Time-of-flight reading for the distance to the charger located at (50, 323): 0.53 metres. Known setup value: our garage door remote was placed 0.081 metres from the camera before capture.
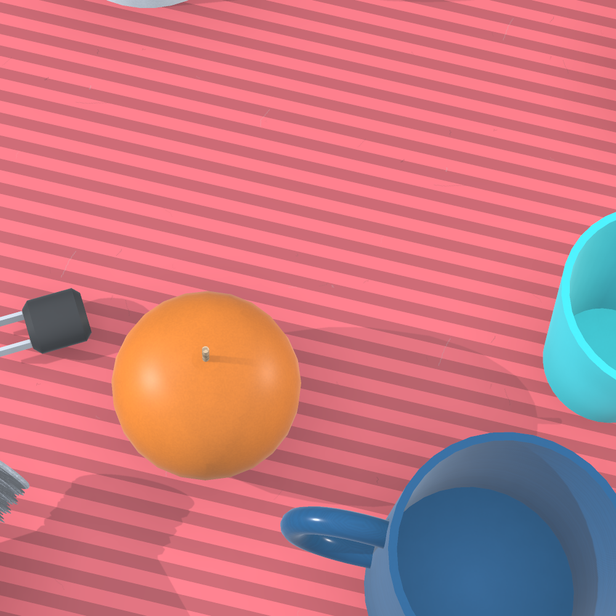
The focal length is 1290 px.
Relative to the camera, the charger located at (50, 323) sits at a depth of 0.53 metres.
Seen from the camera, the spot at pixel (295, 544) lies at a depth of 0.49 metres.
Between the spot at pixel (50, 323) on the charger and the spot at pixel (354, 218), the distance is 0.142 metres.
